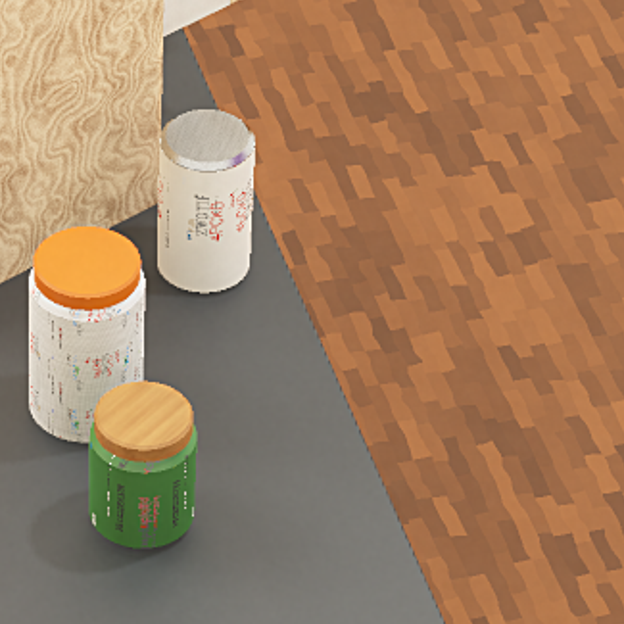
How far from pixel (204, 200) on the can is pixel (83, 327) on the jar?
18 cm.

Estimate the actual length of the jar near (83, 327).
15 cm.

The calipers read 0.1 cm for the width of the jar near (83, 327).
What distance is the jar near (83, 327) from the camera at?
259 cm.

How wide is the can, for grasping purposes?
6 cm.

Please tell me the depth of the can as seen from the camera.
272 cm.

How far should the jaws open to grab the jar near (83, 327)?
Roughly 8 cm. The 0.1 cm figure must have the wrong number or unit.

